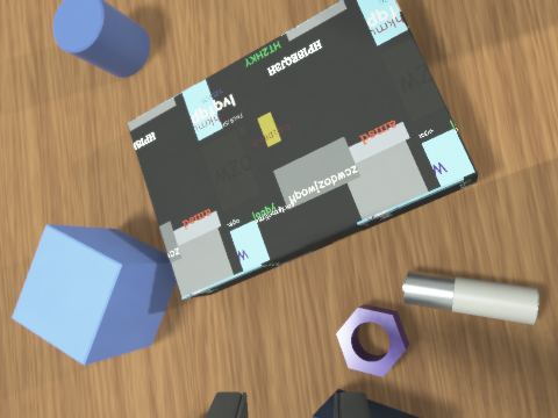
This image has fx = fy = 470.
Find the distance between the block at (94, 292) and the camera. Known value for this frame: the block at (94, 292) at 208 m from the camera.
About 208 mm, going by the photo. Is 208 m a typo?
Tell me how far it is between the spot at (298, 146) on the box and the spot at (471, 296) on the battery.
92 mm
